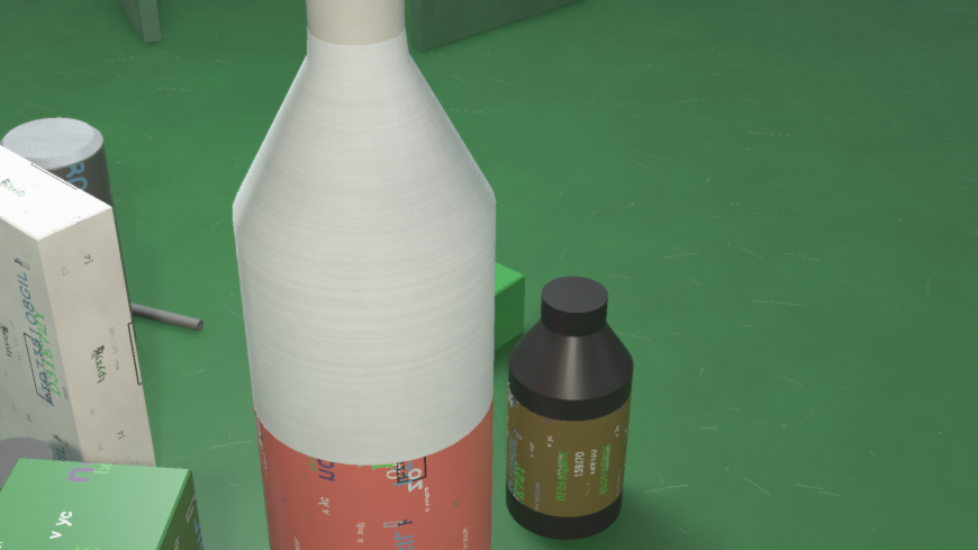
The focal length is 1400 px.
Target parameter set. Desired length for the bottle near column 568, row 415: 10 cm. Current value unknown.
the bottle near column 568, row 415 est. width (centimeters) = 5.6
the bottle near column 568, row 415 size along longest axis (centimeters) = 13
